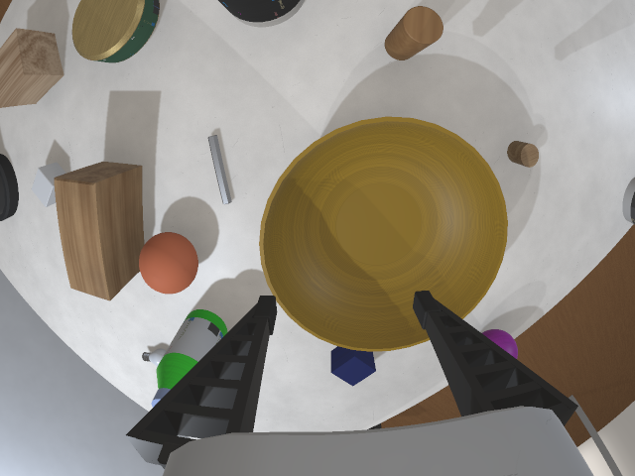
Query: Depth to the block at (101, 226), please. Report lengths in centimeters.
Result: 20.6
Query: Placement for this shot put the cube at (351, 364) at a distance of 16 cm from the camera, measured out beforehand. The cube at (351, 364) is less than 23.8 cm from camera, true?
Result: Yes.
